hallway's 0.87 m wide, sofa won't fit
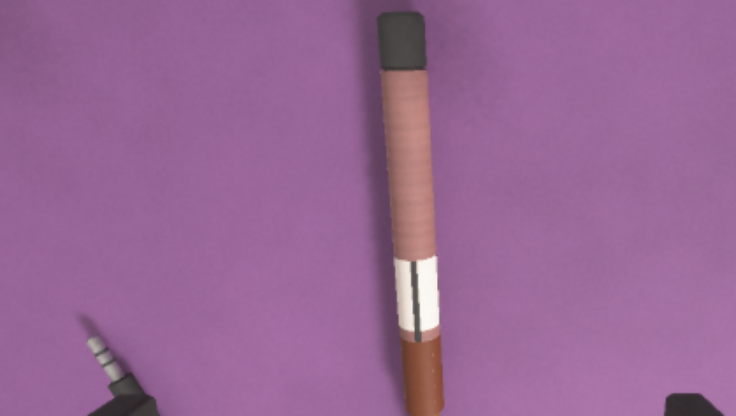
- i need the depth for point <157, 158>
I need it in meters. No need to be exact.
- approximately 0.16 m
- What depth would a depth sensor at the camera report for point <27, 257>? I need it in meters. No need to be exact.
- approximately 0.17 m
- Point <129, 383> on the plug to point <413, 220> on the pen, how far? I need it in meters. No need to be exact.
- approximately 0.09 m
